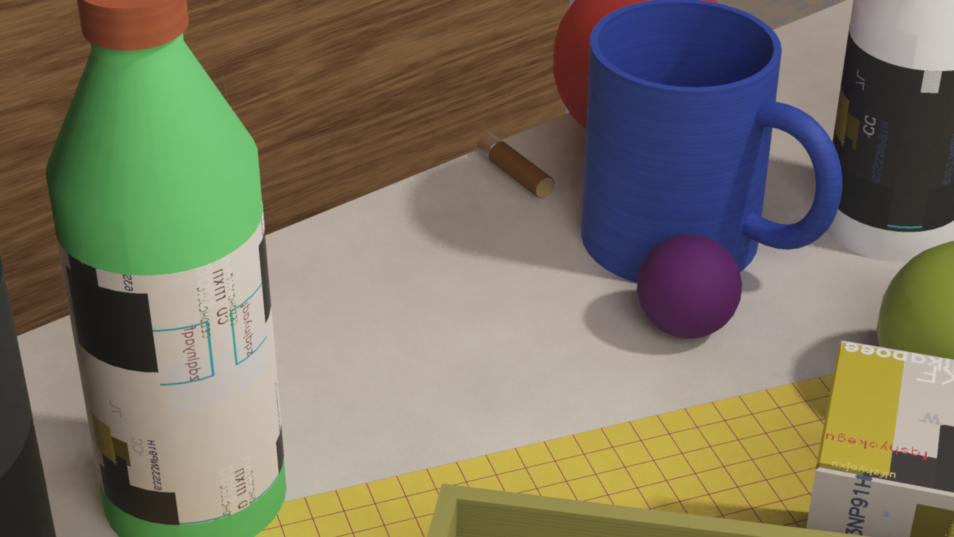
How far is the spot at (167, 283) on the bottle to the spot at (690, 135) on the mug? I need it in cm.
23 centimetres

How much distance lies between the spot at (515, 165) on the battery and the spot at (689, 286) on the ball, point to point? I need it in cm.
13.5 centimetres

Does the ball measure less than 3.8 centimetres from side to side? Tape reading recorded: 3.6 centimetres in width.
Yes

